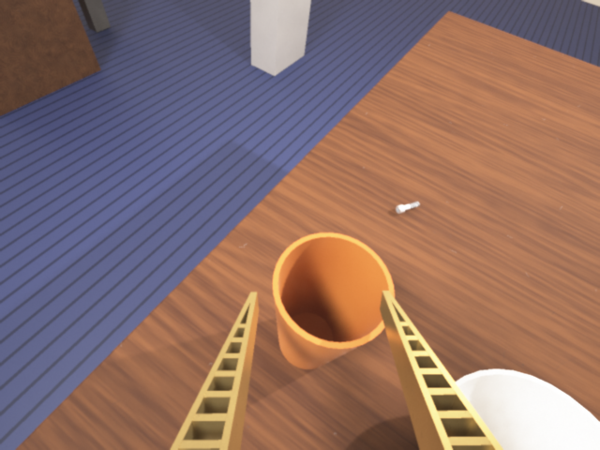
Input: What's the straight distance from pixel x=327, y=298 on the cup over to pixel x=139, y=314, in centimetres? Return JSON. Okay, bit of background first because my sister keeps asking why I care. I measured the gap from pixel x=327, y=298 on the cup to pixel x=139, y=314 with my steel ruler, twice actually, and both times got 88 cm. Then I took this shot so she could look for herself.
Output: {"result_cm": 88}
